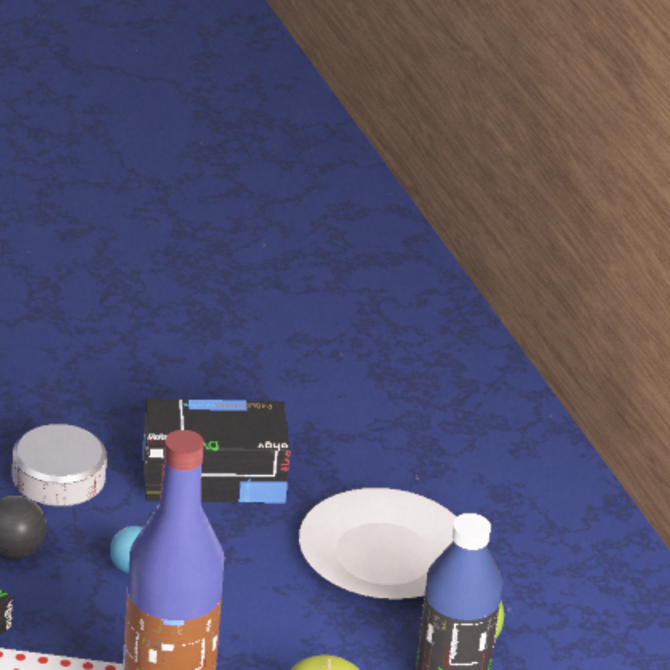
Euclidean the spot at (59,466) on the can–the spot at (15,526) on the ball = 0.11 metres
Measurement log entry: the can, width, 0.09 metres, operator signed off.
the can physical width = 0.09 metres
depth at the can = 3.23 metres
